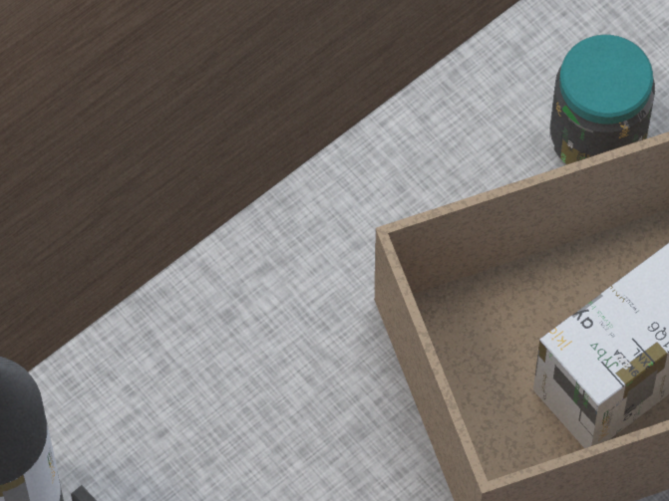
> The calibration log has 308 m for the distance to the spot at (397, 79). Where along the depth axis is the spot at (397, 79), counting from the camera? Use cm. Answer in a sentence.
About 308 cm, going by the photo. Is 308 m a typo?
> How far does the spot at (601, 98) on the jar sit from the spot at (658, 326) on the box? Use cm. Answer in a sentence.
The distance is about 17 cm.
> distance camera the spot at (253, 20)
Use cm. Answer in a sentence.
It's about 277 cm away.
